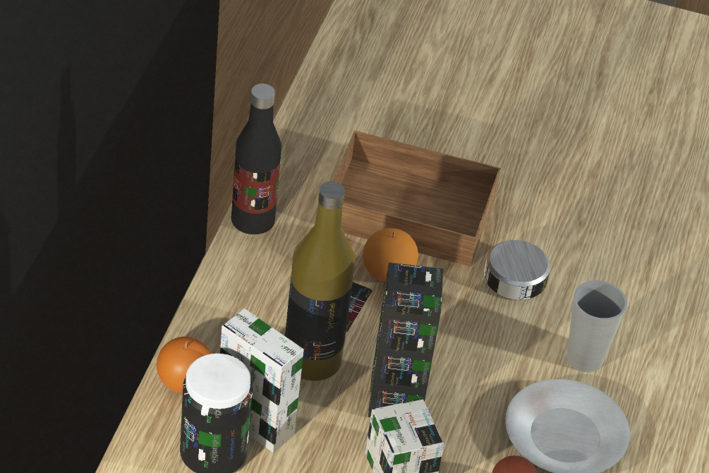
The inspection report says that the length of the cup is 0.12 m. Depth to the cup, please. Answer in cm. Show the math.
True size = 12.0 cm (as stated)
Edge pixels: (591, 372), (602, 281)
Size in pixels = √((602 - 591)² + (372 - 281)²) = 92 px
Focal length ≈ 2060 px
Depth = focal length × true size / size in pixels = 2060 × 12.0 / 92 = 268.7 cm
